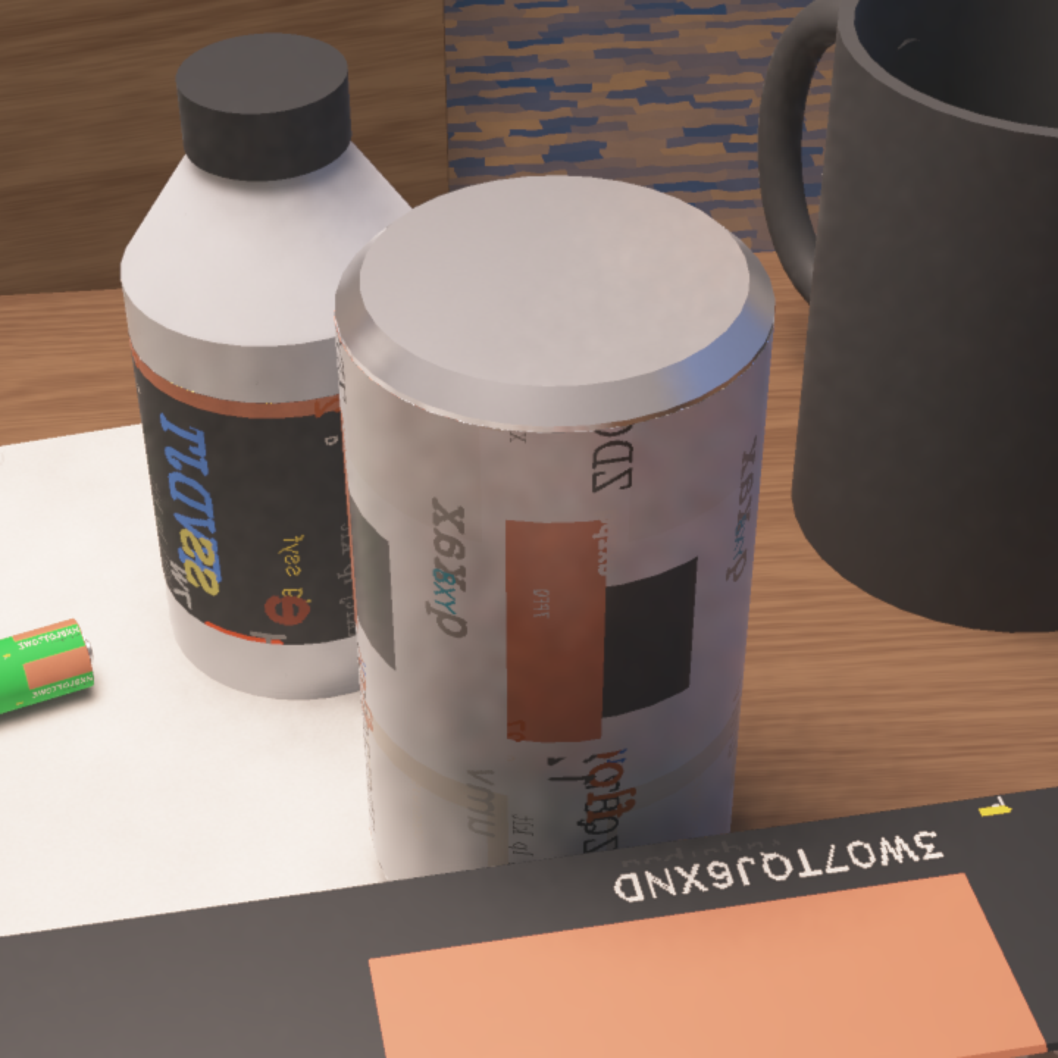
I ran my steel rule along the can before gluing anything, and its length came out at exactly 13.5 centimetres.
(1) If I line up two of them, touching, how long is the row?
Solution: 27 centimetres
